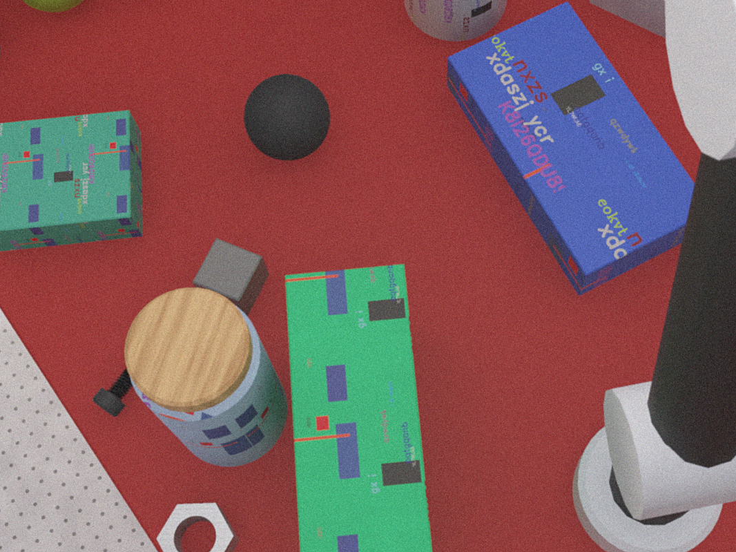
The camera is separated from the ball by 0.698 meters.
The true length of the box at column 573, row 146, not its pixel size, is 0.181 meters.
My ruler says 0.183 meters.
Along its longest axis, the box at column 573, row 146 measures 0.183 meters.
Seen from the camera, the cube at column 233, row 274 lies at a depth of 0.69 meters.
